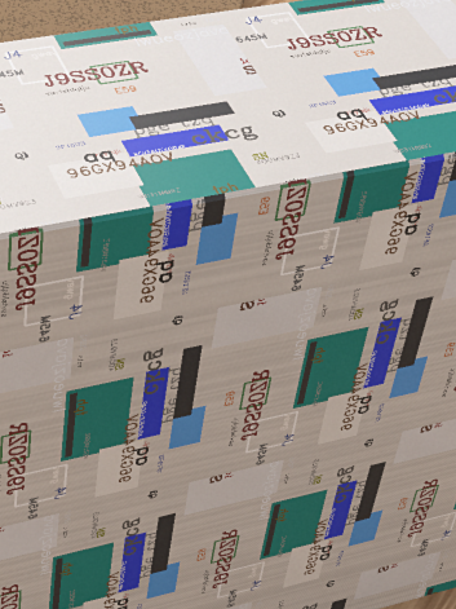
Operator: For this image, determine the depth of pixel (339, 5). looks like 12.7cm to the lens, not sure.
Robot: 35.4cm
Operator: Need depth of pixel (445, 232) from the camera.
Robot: 33.6cm
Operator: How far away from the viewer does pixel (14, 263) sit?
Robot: 29.4cm
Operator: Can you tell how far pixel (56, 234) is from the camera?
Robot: 29.3cm
